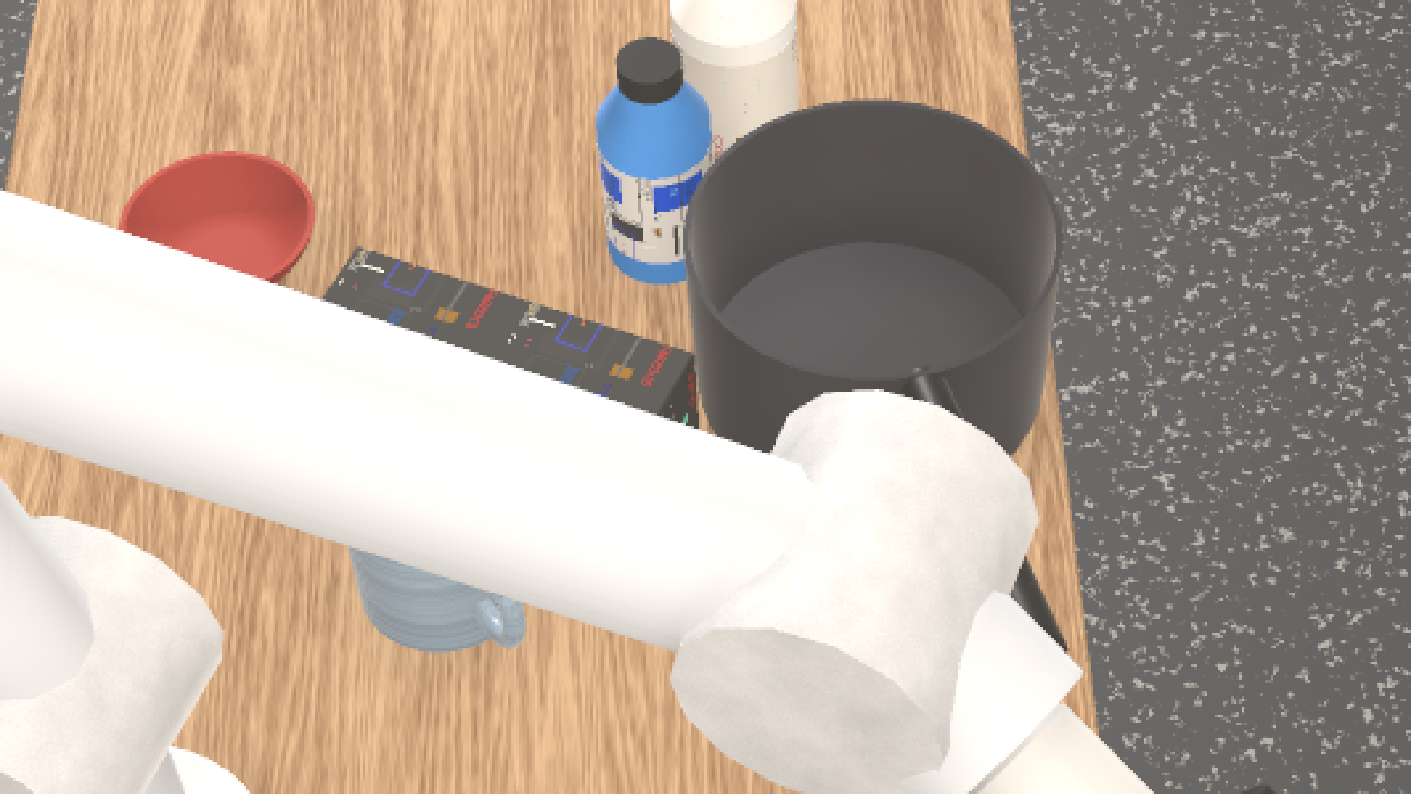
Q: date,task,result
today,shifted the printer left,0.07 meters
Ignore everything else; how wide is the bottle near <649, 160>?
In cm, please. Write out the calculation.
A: Depth ≈ 129.1 cm
Endpoints: (599, 160), (710, 160)
Size in the image = 710 − 599 = 111 px
Focal length ≈ 2770 px
Actual size = depth × size in the image ÷ focal length = 129.1 × 111 ÷ 2770 = 5.2 cm
